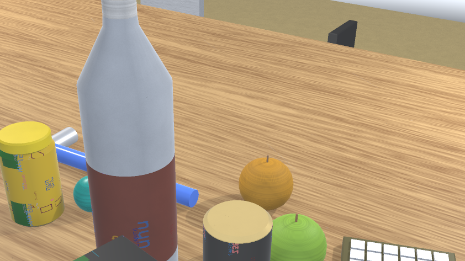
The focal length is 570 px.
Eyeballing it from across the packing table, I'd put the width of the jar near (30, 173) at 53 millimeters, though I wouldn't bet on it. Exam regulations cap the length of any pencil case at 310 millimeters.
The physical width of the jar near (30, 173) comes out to 65 millimeters.
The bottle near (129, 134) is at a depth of 513 millimeters.
